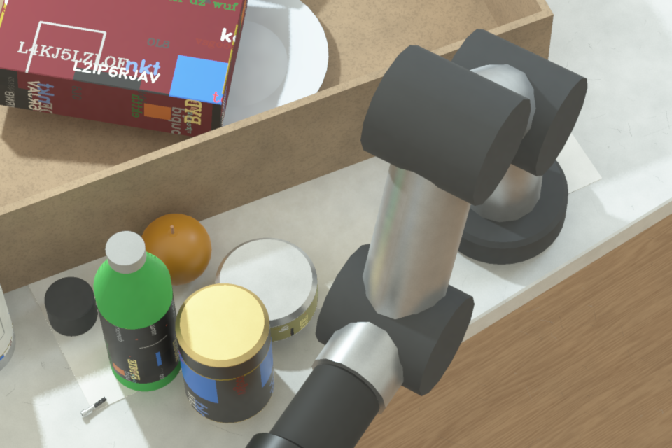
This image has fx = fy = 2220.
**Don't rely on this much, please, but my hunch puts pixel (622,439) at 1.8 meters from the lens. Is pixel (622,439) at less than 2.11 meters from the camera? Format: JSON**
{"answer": false}

